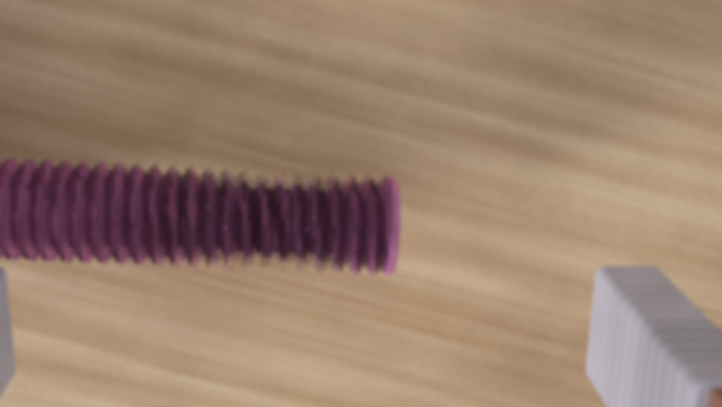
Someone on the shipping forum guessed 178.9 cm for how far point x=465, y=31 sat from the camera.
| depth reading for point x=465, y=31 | 14.1 cm. |
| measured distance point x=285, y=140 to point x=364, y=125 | 1.4 cm. |
